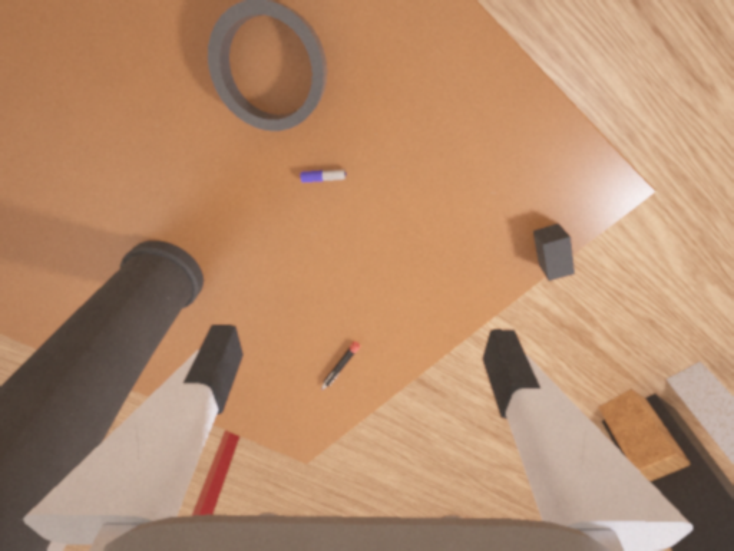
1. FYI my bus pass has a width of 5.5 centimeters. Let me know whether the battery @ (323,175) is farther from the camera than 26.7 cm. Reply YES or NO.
YES
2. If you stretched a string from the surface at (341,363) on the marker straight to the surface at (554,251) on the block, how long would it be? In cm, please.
roughly 30 cm
